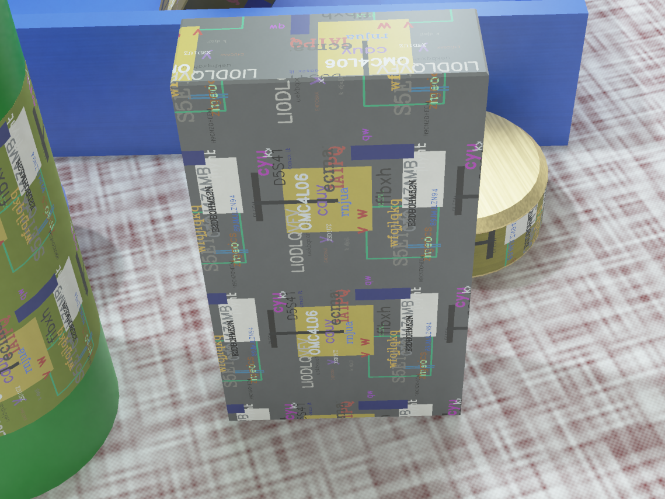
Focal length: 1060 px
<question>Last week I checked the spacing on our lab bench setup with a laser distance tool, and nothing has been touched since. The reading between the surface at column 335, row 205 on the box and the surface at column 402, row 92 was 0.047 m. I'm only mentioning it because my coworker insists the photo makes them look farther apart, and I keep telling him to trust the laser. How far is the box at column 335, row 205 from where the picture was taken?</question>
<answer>It's 0.329 m away.</answer>
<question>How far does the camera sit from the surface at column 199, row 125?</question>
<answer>Depth: 0.306 m.</answer>
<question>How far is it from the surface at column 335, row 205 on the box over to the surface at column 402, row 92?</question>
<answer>I get 0.047 m.</answer>
